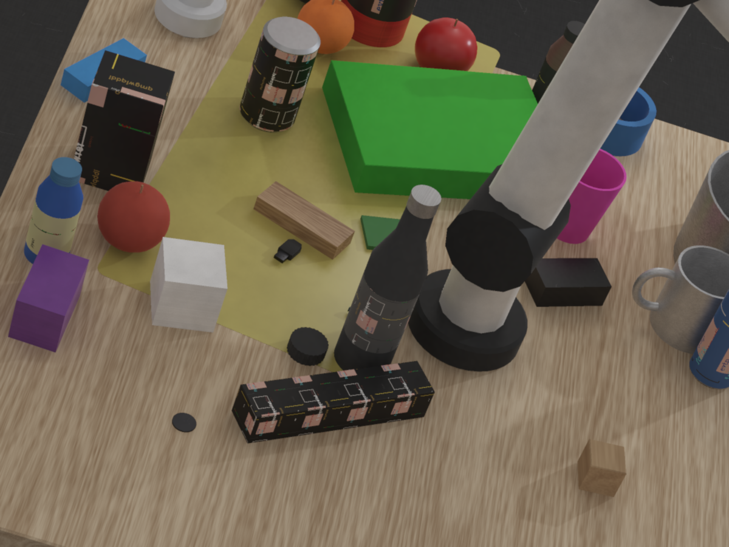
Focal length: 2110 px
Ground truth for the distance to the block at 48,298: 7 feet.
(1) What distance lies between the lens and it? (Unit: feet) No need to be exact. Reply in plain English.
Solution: It's 7 feet away.
